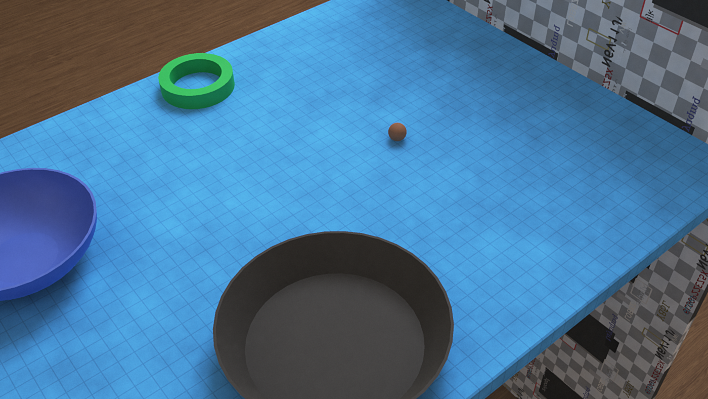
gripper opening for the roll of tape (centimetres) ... 10
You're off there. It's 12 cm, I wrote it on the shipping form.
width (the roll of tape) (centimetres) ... 12
